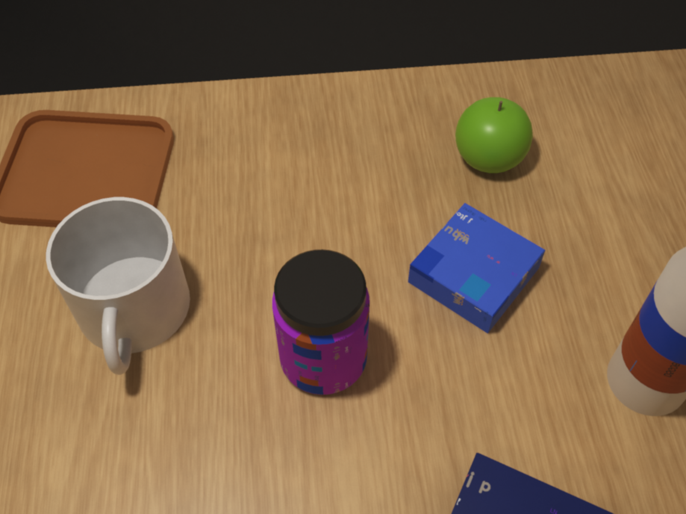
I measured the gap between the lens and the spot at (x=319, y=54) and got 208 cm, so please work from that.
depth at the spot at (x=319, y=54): 208 cm
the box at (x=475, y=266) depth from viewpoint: 64.9 cm
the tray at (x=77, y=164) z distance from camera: 74.2 cm
